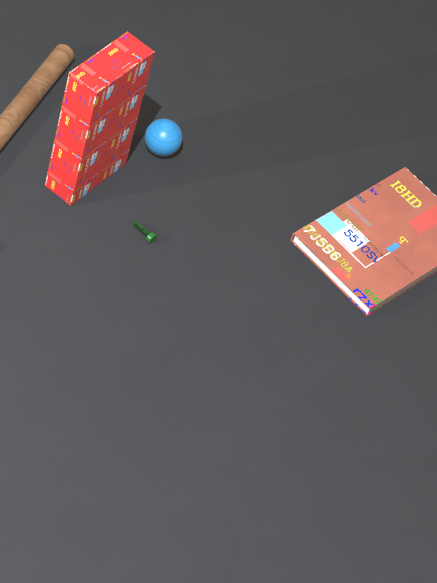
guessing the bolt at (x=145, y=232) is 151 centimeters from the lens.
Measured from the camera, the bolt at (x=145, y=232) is 222 centimeters away.
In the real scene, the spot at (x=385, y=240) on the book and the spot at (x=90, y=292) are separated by 35 centimeters, point to point.
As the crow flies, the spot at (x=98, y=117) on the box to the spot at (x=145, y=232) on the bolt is 15 centimeters.
